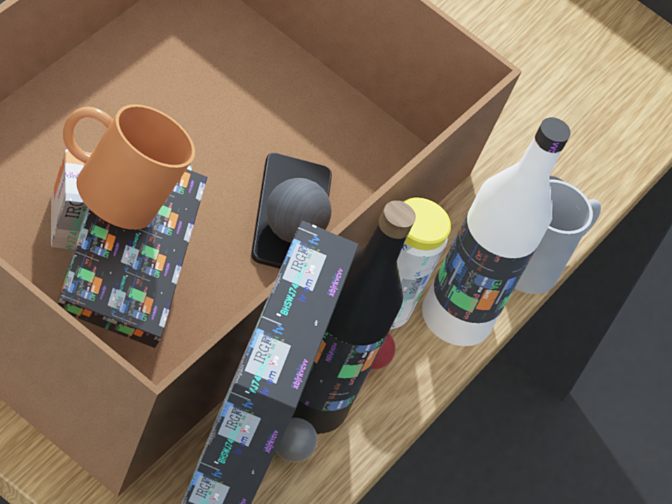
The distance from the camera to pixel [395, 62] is 2.73 meters.
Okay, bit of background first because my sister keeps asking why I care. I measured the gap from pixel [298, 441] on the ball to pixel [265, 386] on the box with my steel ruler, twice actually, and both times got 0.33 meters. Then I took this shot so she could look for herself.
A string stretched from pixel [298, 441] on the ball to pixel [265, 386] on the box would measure 0.33 meters.
